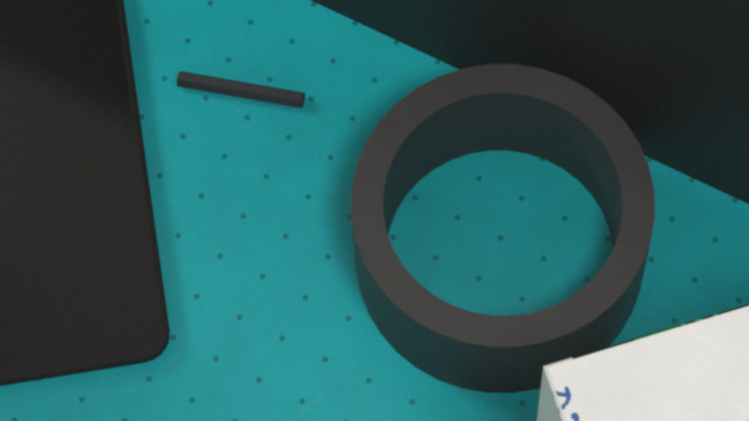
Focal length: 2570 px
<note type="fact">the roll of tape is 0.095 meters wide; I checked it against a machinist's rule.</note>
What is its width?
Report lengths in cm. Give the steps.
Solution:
Real size ≈ 9.5 cm (as stated)
So the width is 9.5 cm.
